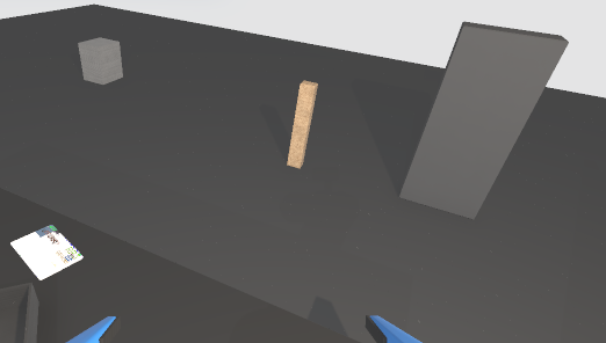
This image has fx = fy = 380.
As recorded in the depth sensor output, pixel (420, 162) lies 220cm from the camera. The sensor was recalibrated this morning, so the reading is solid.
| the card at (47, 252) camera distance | 49cm |
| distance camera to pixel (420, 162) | 220cm |
